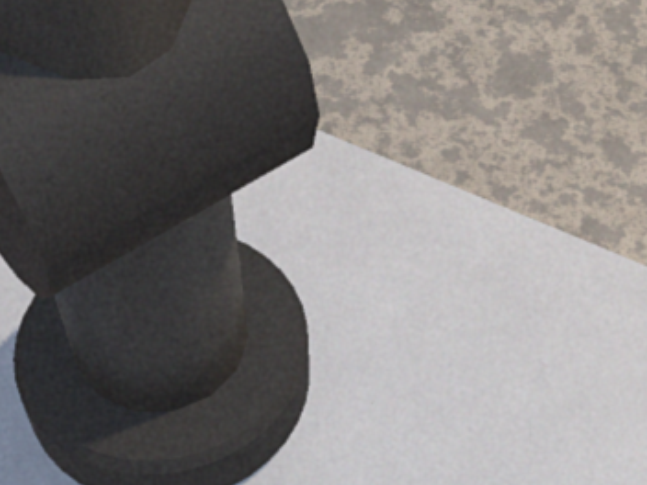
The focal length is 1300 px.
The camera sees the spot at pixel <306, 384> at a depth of 55.1 centimeters.
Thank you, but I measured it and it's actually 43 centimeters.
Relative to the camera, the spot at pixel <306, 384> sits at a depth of 43 centimeters.
